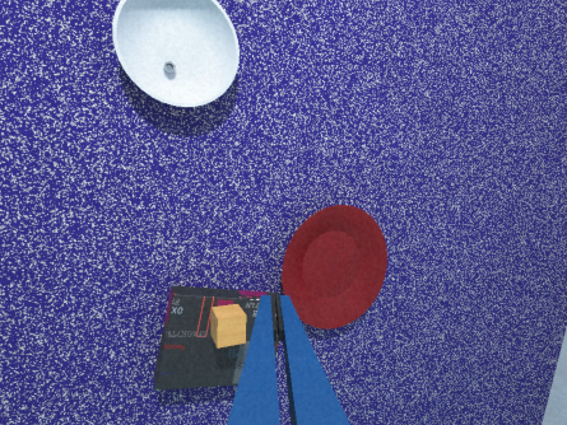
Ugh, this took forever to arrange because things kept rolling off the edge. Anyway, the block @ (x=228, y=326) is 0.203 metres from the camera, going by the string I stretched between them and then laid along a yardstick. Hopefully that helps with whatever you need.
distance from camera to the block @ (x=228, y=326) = 0.203 metres
